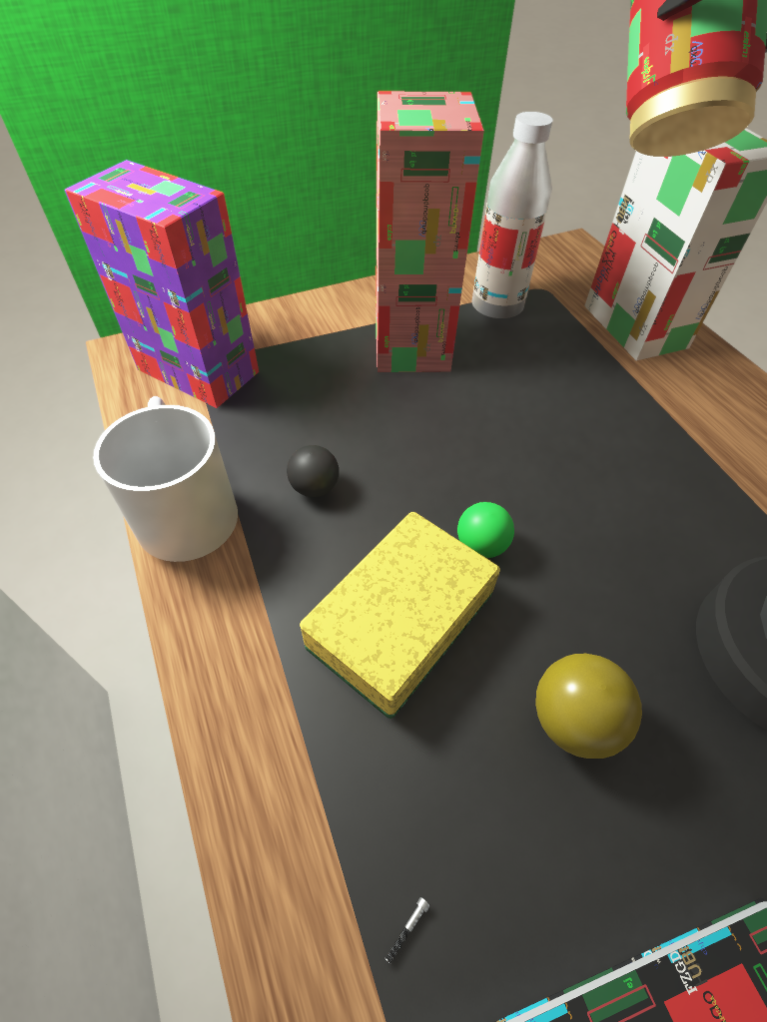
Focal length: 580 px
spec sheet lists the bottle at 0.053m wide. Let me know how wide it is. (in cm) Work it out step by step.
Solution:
Physical size ~ 5.3 cm (your figure)
Answer: 5.3 cm
